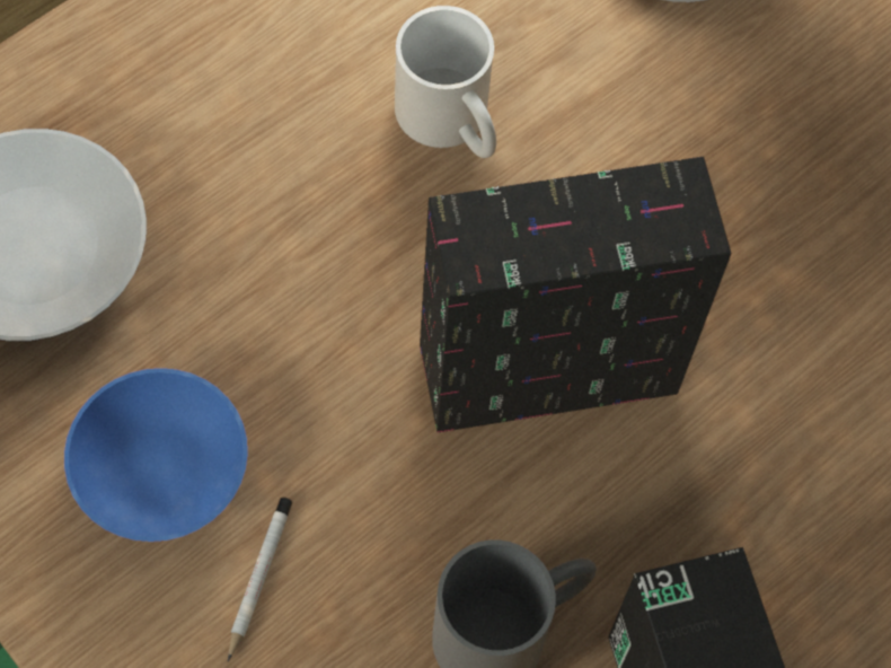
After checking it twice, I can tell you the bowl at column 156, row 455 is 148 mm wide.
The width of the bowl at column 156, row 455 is 148 mm.
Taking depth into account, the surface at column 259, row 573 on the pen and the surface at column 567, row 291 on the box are 361 mm apart.
